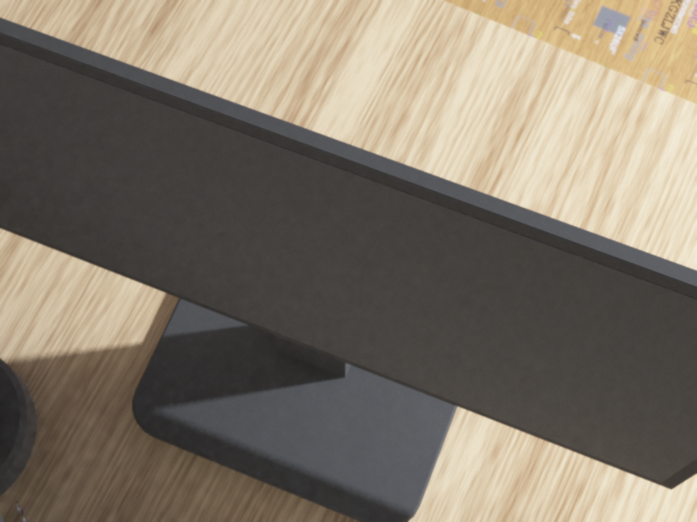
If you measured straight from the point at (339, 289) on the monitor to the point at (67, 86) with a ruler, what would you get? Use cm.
19
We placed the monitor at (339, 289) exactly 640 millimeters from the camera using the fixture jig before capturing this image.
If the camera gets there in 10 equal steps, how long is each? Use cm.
6.4
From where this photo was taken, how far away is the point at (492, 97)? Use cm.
94.6
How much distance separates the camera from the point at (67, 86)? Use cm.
52.6
